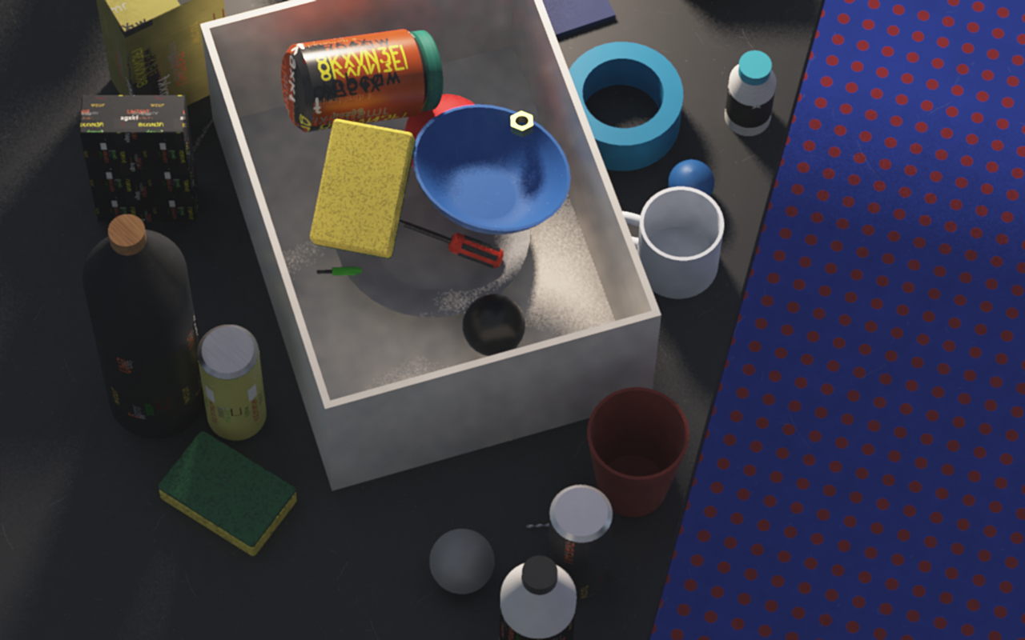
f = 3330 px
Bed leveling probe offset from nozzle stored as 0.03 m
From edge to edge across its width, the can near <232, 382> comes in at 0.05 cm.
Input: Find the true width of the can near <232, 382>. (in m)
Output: 0.05 cm can't be right. It looks like about 0.05 m.
